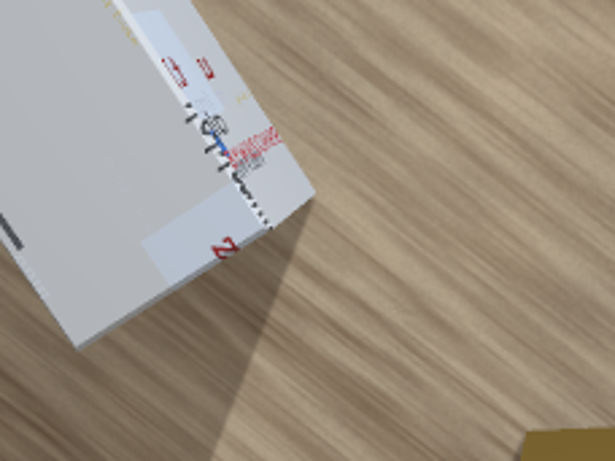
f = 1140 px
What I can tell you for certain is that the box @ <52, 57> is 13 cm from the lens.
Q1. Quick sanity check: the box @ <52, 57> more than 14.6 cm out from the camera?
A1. no

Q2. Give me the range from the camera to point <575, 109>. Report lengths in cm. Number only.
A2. 13.6

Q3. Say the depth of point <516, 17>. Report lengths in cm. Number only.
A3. 13.5

